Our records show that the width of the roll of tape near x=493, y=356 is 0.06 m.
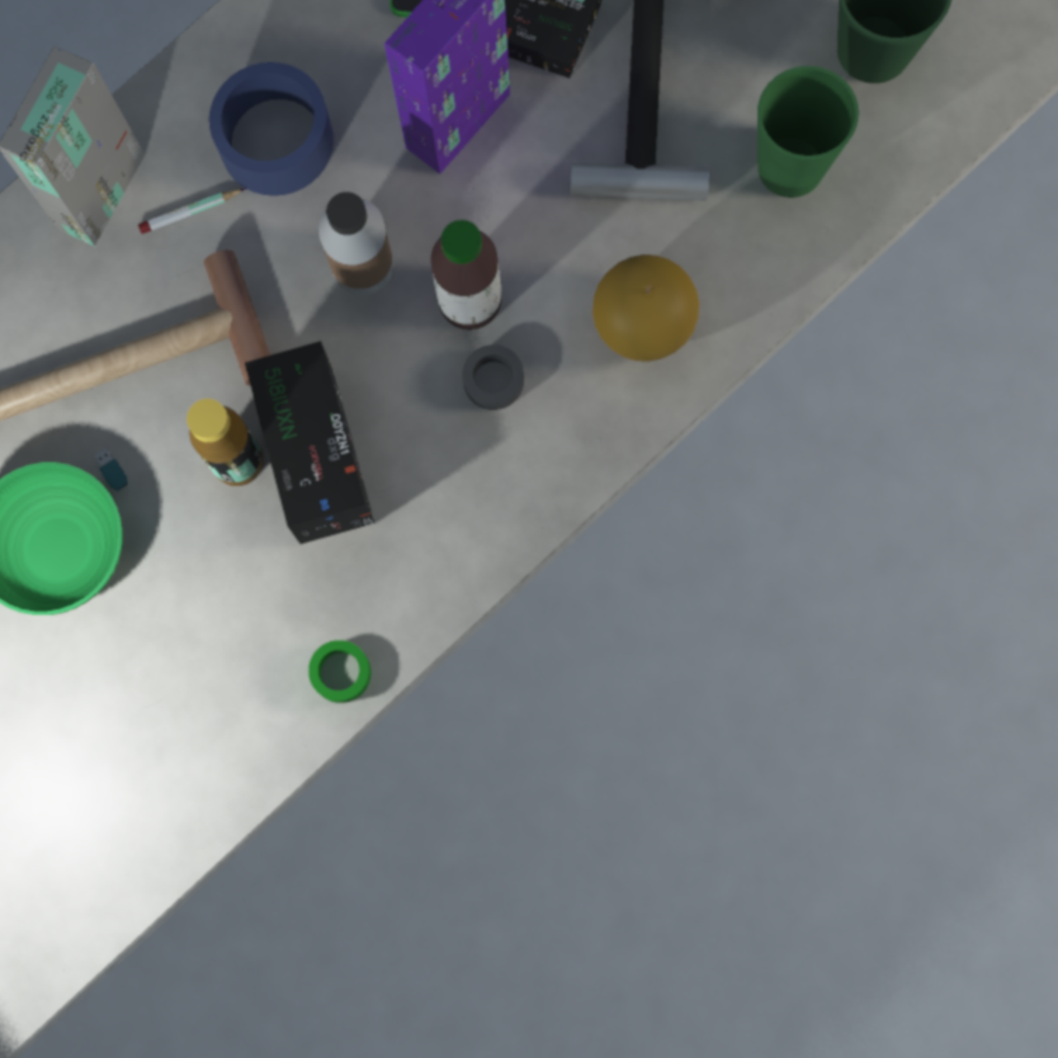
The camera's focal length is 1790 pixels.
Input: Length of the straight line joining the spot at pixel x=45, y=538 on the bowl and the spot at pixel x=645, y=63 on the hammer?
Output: 0.78 m
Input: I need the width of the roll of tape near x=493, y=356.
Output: 0.06 m
